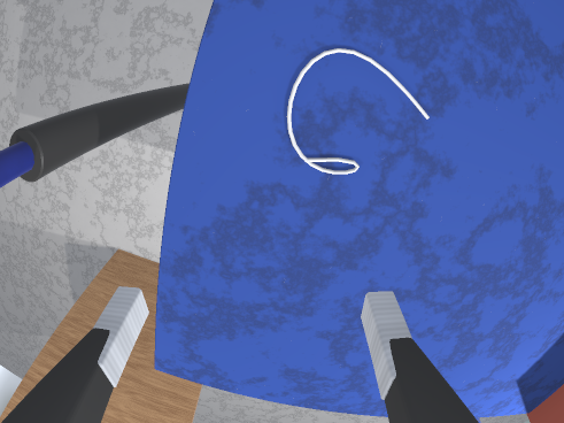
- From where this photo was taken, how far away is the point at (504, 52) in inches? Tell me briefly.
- Roughly 10.8 inches.
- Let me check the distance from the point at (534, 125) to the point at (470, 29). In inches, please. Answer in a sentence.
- It's about 6.4 inches.
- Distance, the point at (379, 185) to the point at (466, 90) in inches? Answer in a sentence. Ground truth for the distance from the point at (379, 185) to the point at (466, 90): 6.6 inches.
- I get 6.6 inches.
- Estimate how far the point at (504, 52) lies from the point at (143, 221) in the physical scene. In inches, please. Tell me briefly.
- Straight line: 63.5 inches.
